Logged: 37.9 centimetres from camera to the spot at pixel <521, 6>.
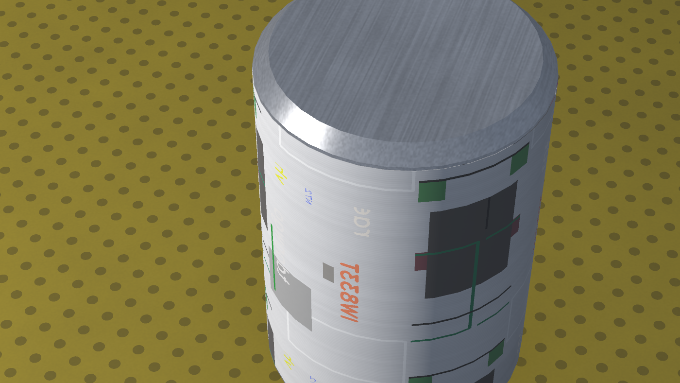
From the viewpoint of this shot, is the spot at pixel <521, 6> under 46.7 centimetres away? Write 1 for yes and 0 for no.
1
